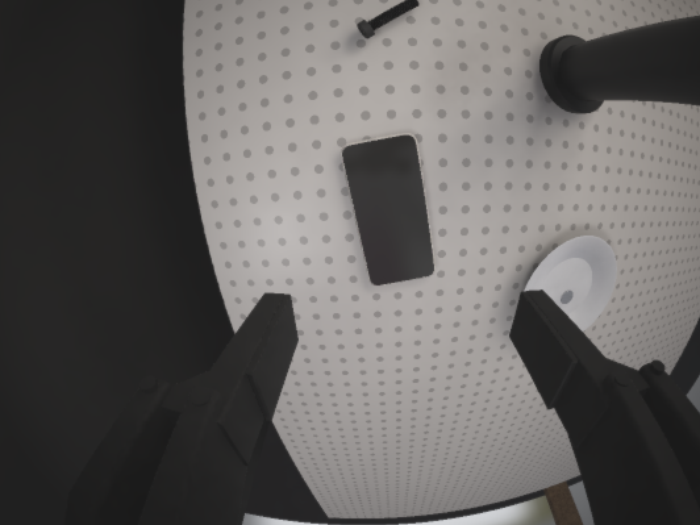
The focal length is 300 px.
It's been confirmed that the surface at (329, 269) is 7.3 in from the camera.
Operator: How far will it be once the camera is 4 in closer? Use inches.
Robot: 3.3 in
